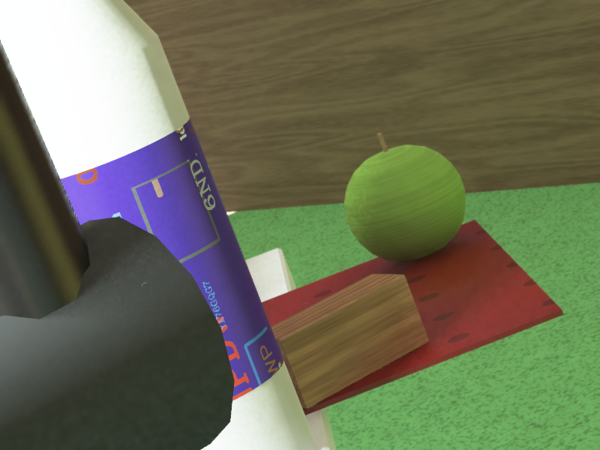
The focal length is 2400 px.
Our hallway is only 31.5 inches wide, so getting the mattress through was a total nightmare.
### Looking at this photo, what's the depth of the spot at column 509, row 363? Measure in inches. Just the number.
146.4

